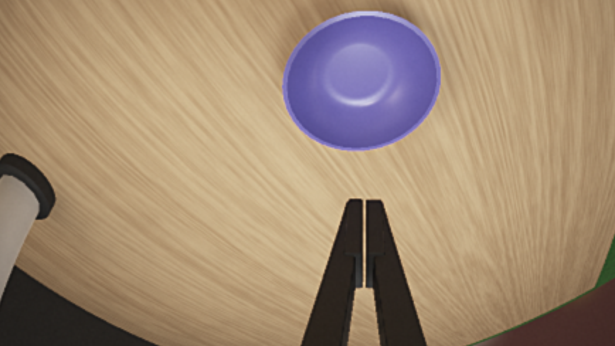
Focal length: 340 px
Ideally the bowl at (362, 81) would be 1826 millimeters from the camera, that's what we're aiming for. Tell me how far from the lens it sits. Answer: 237 millimeters
